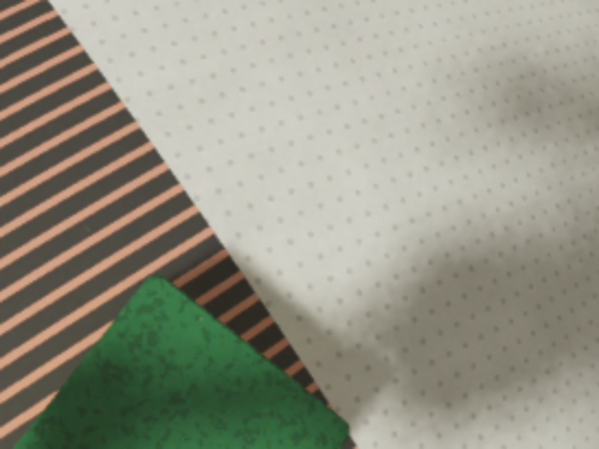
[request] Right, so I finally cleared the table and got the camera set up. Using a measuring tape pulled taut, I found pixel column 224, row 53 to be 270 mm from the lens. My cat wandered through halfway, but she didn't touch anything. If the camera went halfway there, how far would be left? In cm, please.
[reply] 13.5 centimetres.
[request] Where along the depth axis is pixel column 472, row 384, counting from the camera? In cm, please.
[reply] 26.7 centimetres.
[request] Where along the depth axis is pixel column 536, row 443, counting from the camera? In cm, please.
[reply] 27.1 centimetres.
